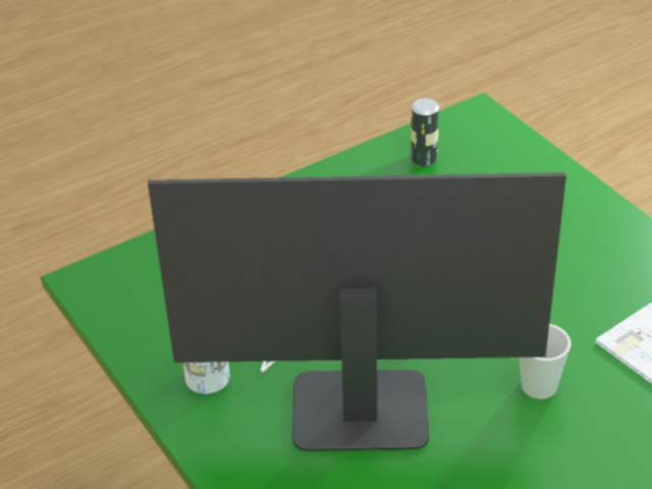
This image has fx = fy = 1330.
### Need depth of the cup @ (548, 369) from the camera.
7 feet

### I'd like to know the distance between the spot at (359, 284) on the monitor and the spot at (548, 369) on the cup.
1.2 feet

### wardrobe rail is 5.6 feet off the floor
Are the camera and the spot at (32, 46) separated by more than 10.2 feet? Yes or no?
yes

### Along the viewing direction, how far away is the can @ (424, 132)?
8.6 feet

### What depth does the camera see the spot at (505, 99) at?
13.6 feet

